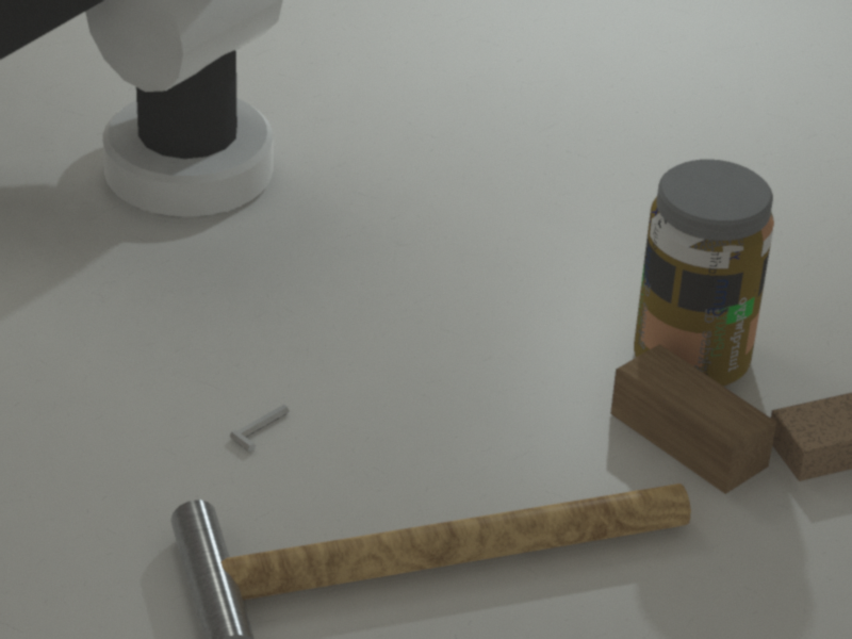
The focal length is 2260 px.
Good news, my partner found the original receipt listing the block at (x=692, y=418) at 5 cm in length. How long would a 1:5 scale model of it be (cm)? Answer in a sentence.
Going by the figure you gave, it's 1 cm.

